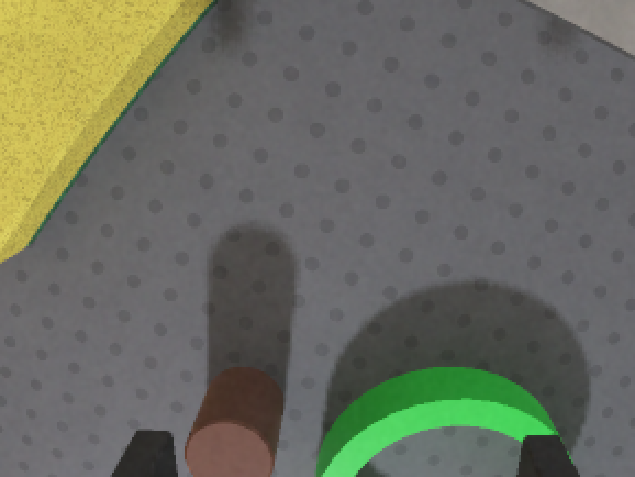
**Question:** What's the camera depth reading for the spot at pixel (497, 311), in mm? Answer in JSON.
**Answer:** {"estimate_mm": 216}

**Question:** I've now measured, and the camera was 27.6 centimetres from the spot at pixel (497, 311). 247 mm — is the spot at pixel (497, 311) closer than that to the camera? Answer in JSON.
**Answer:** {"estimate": false}

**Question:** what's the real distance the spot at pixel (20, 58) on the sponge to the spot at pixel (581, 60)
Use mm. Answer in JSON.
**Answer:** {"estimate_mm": 215}

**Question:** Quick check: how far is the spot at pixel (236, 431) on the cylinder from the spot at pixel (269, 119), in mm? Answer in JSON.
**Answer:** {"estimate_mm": 123}

